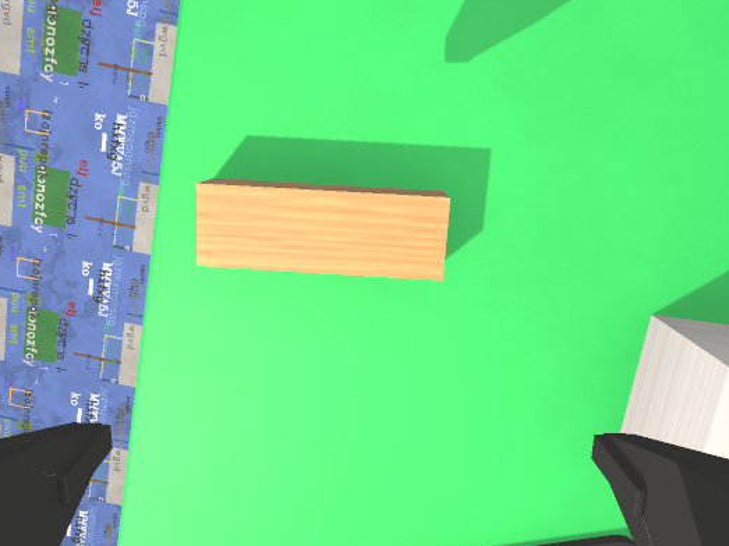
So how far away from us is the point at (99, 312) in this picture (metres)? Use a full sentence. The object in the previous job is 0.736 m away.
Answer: Relative to the camera, the point at (99, 312) sits at a depth of 1.182 m.
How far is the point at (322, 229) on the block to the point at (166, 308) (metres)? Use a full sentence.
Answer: The segment joining the point at (322, 229) on the block and the point at (166, 308) has a length of 0.079 m.
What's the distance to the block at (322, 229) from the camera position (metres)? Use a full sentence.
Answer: The z-distance from the camera to the block at (322, 229) is 0.213 m.
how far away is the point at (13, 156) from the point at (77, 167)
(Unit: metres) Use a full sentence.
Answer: In the real scene, the point at (77, 167) and the point at (13, 156) are separated by 0.121 m, point to point.
